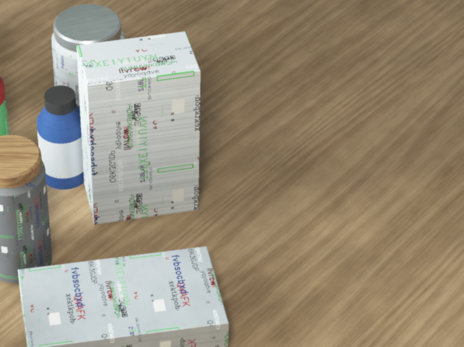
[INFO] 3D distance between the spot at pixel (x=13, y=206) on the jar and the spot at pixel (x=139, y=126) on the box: 5.6 in.
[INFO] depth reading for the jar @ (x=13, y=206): 46.2 in.
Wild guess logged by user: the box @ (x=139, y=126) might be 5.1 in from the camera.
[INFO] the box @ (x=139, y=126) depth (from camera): 48.5 in.
